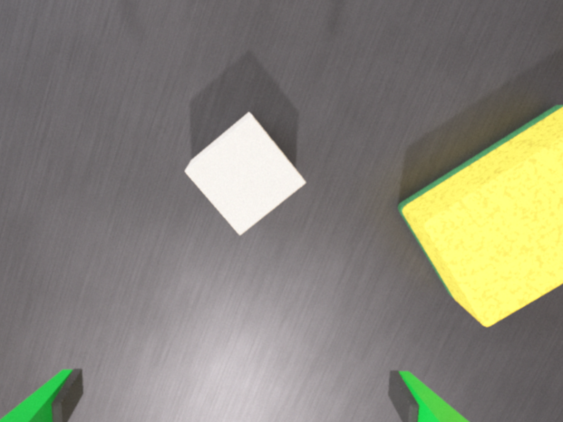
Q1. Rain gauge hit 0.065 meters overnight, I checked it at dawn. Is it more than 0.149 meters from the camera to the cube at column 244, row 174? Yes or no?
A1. Yes

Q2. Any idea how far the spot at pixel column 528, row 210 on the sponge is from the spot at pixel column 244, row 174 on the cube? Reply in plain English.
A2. Around 0.122 meters.

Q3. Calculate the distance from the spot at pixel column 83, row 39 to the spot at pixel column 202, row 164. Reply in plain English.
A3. Approximately 0.084 meters.

